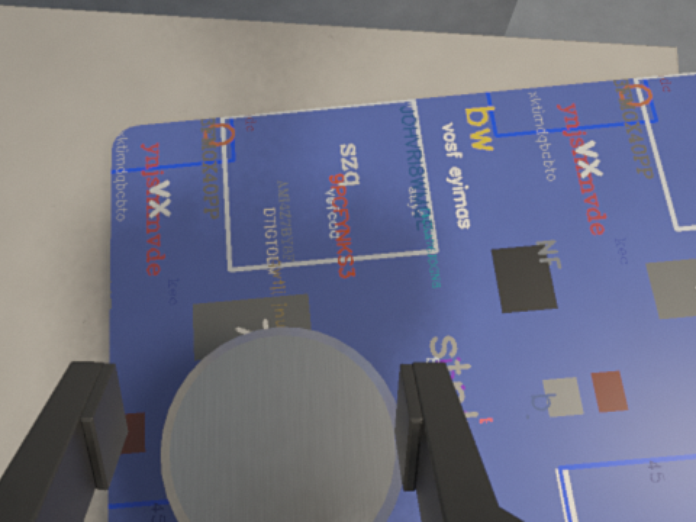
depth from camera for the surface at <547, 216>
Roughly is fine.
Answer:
The z-distance from the camera to the surface at <547, 216> is 29 cm.
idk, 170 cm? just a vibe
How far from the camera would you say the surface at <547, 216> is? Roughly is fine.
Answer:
The camera sees the surface at <547, 216> at a depth of 29 cm.
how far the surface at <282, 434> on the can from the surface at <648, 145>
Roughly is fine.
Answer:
The 3D distance between the surface at <282, 434> on the can and the surface at <648, 145> comes to 20 cm.
